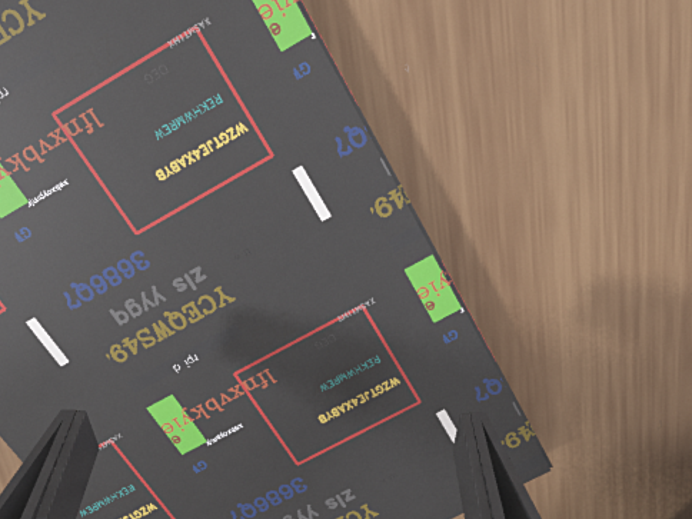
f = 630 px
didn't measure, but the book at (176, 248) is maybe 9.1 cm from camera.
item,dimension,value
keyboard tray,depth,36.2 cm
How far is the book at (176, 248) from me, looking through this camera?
14.5 cm
